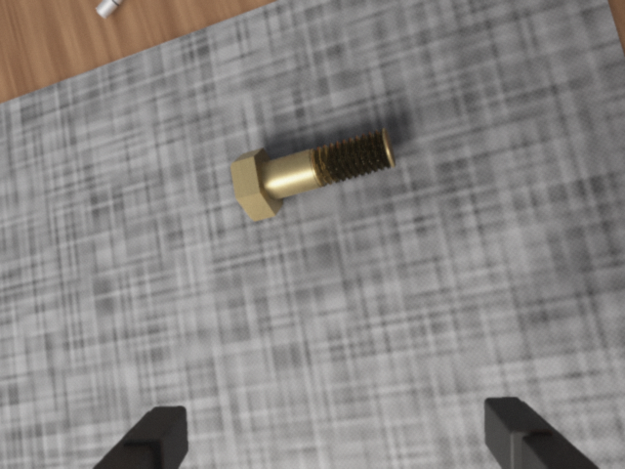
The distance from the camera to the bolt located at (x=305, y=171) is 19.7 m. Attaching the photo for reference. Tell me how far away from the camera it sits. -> About 19.7 centimeters, going by the photo. Is 19.7 m a typo?
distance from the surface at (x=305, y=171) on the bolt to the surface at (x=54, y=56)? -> 16.4 centimeters.
